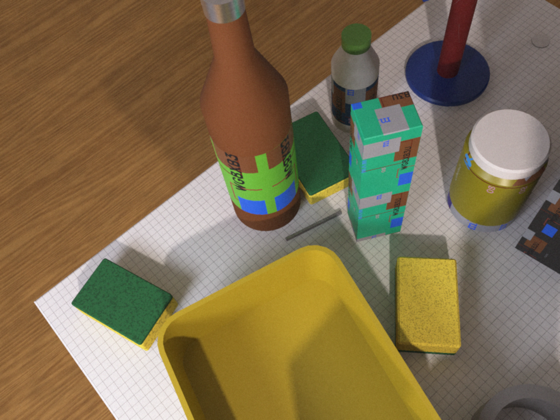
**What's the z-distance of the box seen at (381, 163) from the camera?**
500 millimetres, roughly.

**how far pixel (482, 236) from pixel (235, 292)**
That's roughly 270 millimetres.

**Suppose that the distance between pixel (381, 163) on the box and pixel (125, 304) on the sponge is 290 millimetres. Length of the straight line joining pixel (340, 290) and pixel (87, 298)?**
I get 255 millimetres.

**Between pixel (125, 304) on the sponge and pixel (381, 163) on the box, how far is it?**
It comes to 290 millimetres.

